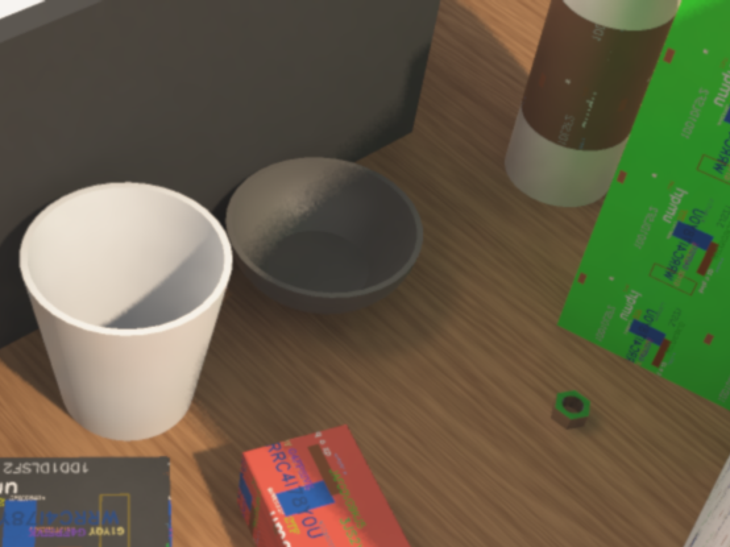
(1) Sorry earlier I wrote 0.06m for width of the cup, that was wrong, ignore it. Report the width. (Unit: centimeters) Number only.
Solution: 8.2
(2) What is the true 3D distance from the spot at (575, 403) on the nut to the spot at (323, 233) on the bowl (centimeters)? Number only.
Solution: 15.9
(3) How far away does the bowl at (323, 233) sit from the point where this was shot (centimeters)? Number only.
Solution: 68.7
